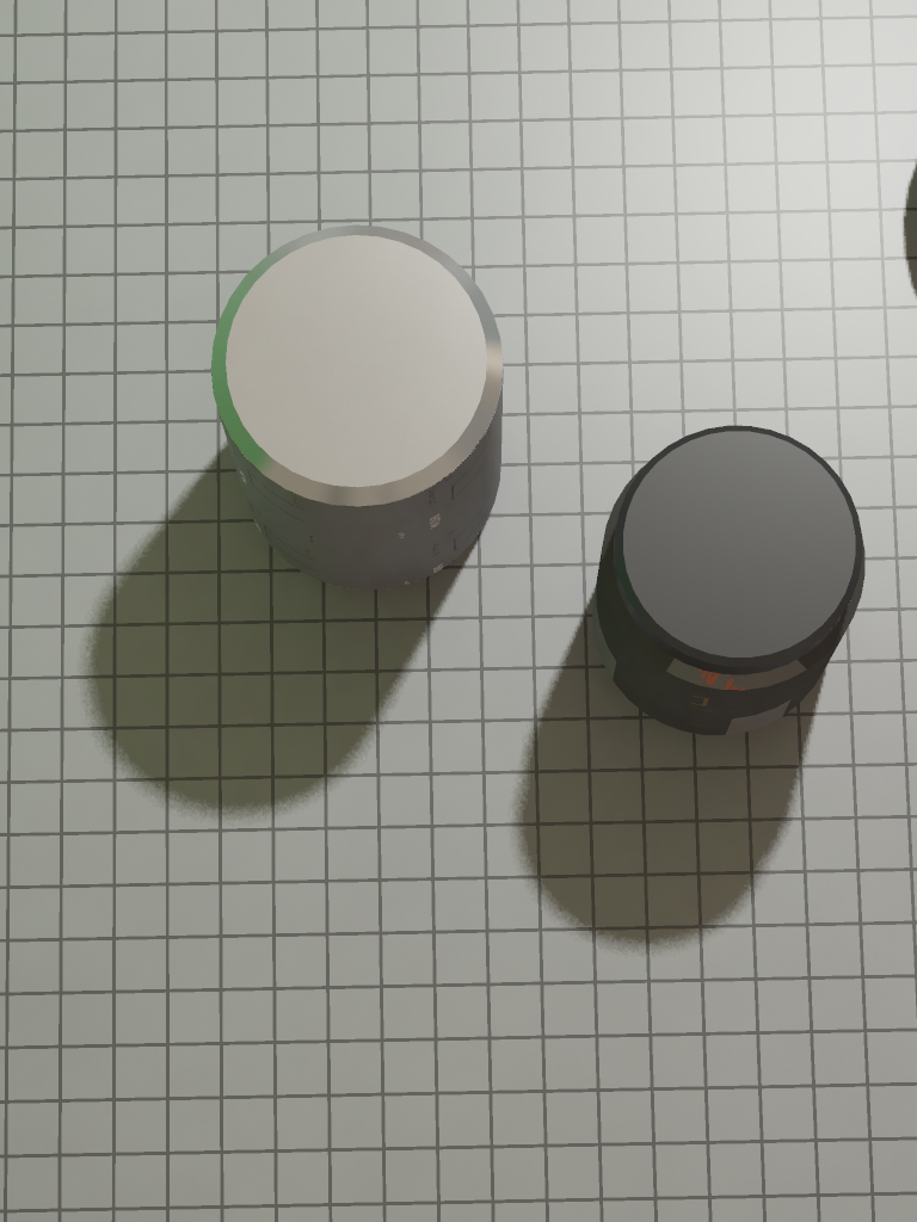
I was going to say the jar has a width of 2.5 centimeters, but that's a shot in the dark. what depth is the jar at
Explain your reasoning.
Actual span ≈ 6.7 cm
Endpoints: (601, 557), (857, 604)
Span in the image = sqrt((857 - 601)^2 + (604 - 557)^2) = 260 px
Focal length ≈ 3280 px
Depth = focal length * actual span / span in the image = 3280 * 6.7 / 260 = 84.5 cm
